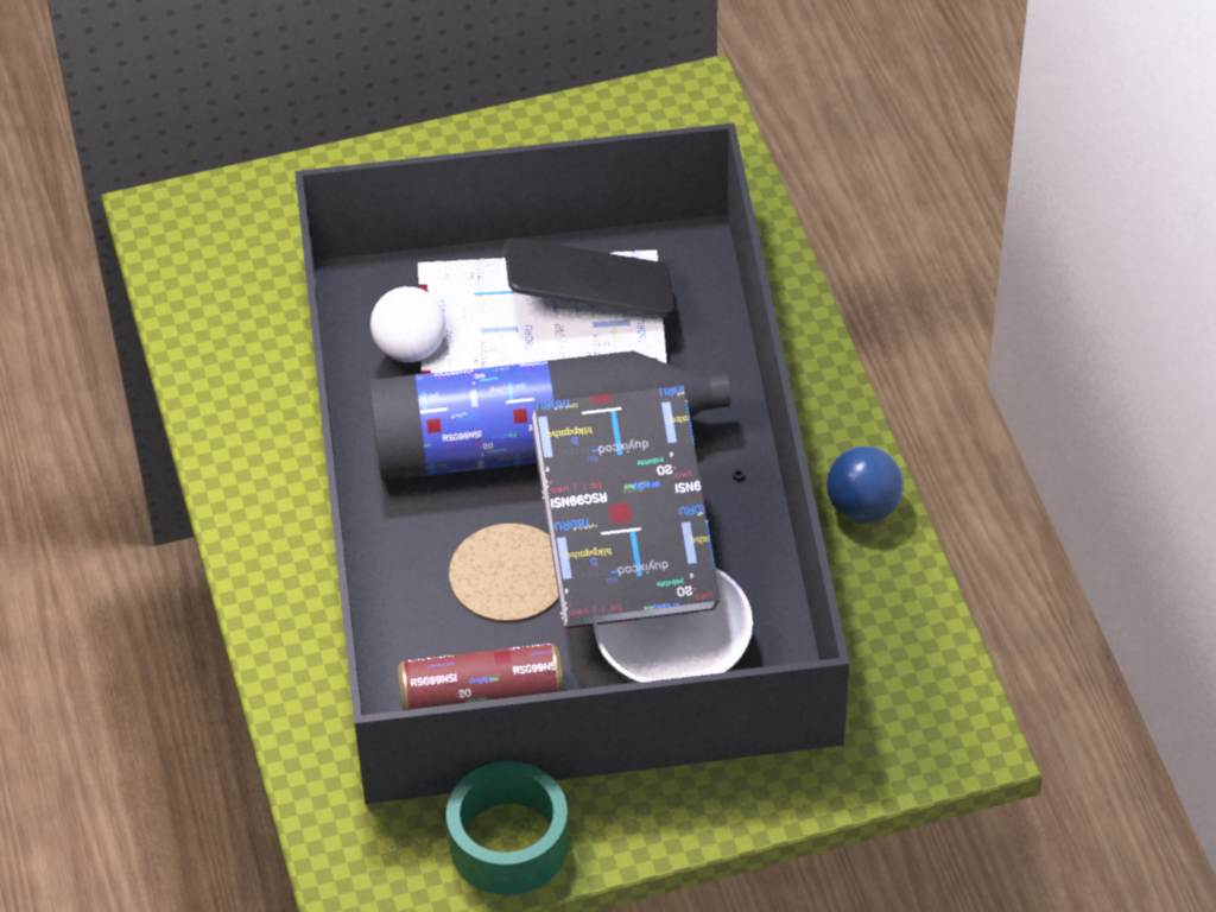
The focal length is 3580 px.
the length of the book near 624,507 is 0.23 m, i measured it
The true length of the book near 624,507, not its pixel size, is 0.23 m.
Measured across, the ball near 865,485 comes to 0.08 m.
